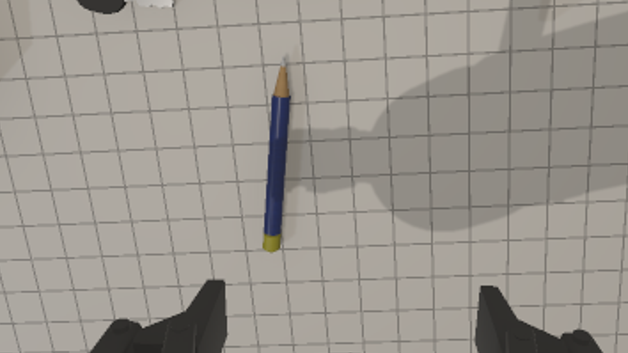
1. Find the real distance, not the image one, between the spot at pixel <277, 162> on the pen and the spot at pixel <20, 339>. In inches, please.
roughly 6.6 inches
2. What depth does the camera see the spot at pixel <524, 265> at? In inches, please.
roughly 10.3 inches
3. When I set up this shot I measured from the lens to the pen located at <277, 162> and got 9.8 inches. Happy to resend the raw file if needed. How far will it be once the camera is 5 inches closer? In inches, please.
4.8 inches
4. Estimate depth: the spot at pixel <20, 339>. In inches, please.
roughly 12 inches
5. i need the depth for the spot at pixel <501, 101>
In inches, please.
roughly 9.3 inches
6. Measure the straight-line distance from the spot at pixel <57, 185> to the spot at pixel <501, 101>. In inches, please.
roughly 8 inches
